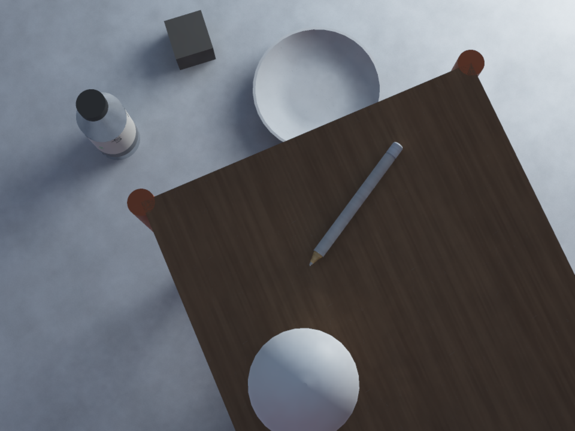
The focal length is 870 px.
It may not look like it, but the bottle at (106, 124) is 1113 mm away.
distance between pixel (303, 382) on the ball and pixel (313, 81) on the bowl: 729 mm
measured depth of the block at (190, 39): 1233 mm
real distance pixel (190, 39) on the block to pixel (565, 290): 714 mm
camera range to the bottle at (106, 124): 1113 mm
